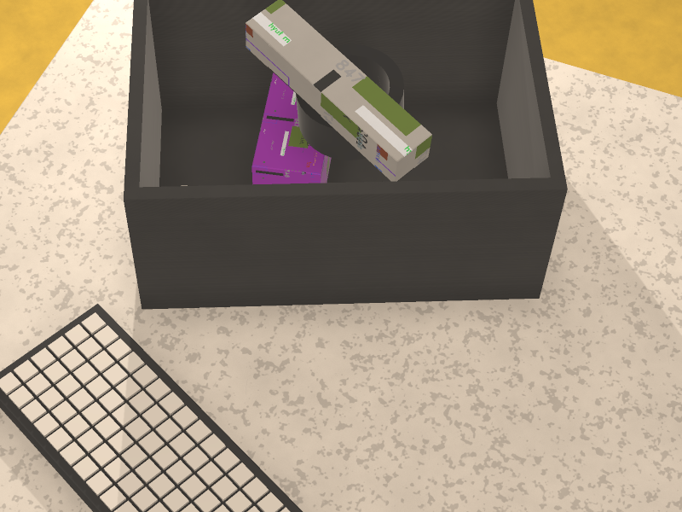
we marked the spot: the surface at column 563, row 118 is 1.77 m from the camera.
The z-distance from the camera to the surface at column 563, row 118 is 1.77 m.
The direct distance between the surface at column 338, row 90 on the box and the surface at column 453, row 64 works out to 0.25 m.
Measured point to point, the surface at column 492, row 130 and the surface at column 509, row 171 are 0.08 m apart.
